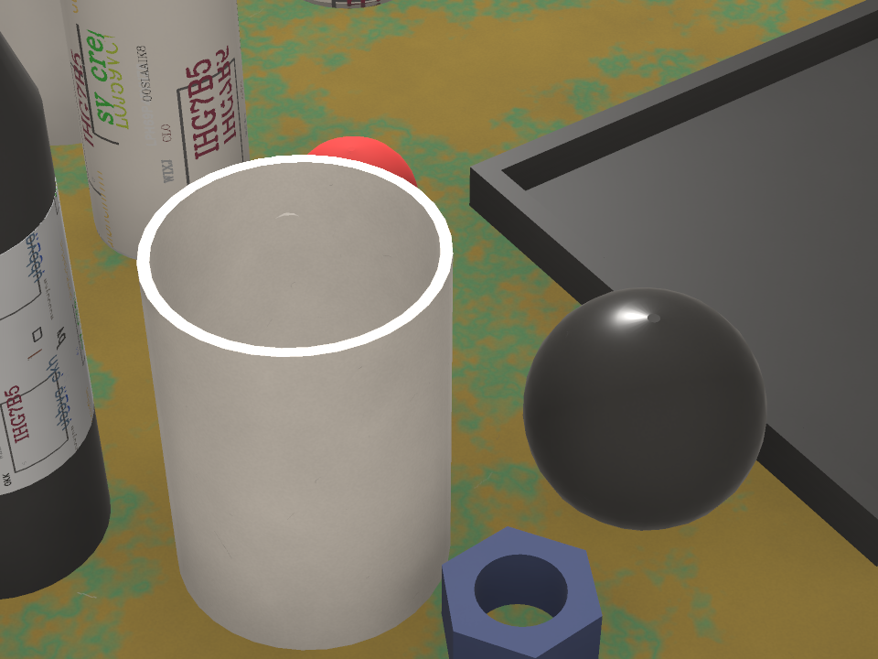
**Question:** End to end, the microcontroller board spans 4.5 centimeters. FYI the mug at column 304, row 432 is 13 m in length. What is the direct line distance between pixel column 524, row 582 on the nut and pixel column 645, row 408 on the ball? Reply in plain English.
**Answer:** 5.9 centimeters or so.

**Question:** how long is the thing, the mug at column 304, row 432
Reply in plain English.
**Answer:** 13 m can't be right. It looks like about 13 centimeters.

